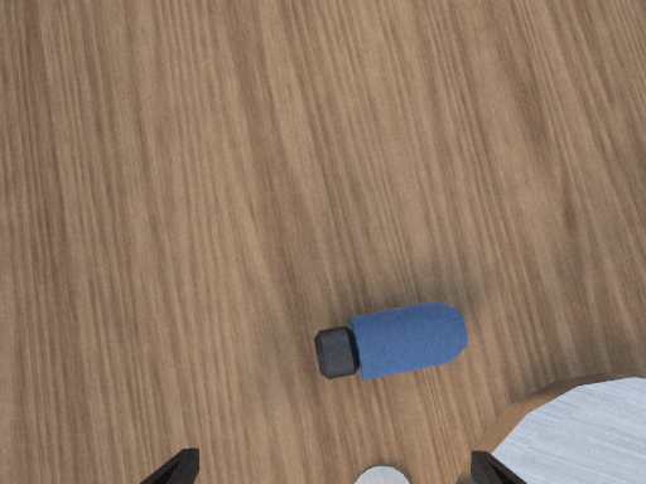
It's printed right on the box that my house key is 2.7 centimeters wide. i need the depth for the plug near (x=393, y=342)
In camera coordinates, the plug near (x=393, y=342) has a depth of 15 centimeters.
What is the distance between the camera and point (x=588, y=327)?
Along the camera's viewing axis, point (x=588, y=327) is 17.5 centimeters out.
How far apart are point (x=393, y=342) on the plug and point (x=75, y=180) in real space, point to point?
Straight-line distance, point (x=393, y=342) on the plug to point (x=75, y=180): 13.5 centimeters.
